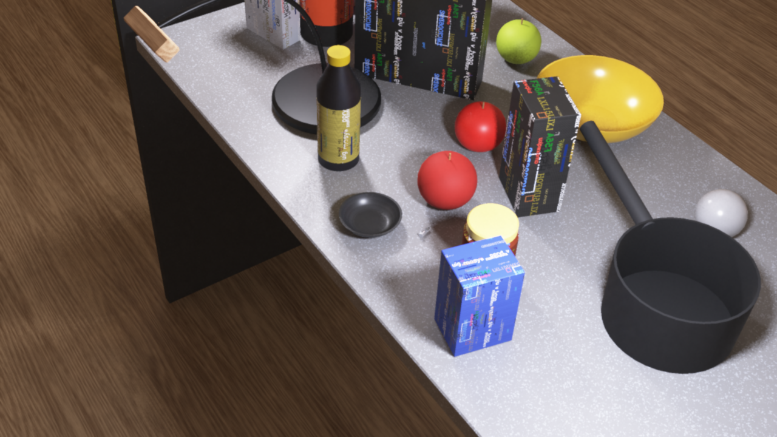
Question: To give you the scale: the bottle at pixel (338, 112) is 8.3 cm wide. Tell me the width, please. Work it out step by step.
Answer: Real span = 8.3 cm (given)
There's nothing to calculate: the width is 8.3 cm.
